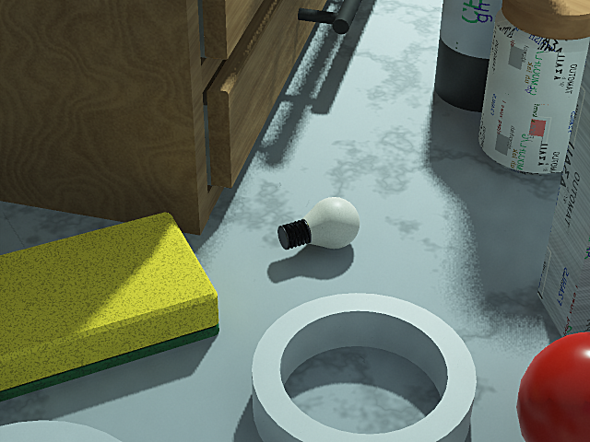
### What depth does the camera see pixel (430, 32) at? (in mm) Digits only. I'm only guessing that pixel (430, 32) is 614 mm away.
776

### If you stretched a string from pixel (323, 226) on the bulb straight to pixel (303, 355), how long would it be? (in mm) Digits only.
82

